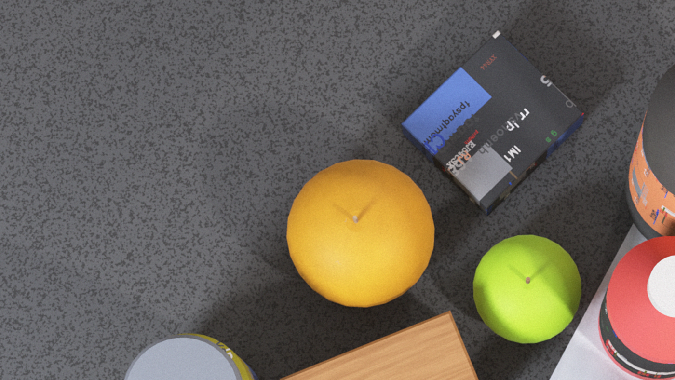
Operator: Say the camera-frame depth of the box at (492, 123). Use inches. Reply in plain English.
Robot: About 46.9 inches.
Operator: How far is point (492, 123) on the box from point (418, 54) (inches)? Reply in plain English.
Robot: Somewhere around 2.9 inches.
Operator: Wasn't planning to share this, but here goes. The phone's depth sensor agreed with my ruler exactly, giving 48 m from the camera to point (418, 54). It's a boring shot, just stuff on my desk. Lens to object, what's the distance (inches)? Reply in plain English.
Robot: That 48 m doesn't fit this picture. I'd estimate 48.5 inches.
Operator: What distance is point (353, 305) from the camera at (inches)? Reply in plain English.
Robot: It's about 45.9 inches away.
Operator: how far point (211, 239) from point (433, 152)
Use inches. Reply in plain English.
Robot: They're about 5.6 inches apart.
